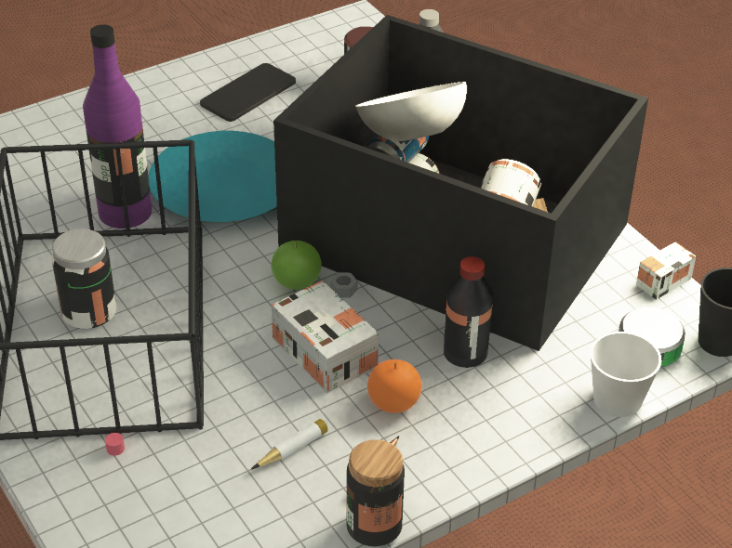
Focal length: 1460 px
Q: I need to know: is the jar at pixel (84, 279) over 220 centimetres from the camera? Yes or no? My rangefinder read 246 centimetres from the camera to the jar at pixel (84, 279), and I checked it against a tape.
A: yes
